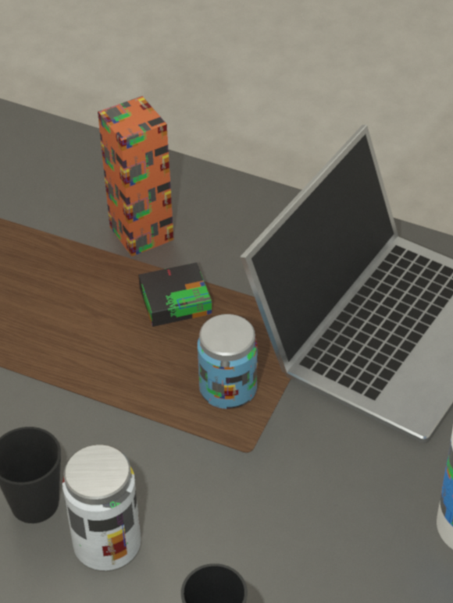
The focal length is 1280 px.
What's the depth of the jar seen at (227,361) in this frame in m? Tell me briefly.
Seen from the camera, the jar seen at (227,361) lies at a depth of 1.56 m.

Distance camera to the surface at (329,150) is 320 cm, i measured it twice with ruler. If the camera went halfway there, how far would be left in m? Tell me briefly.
Going by the figure you gave, it's 1.6 m.

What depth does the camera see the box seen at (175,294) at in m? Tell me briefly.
Relative to the camera, the box seen at (175,294) sits at a depth of 1.76 m.

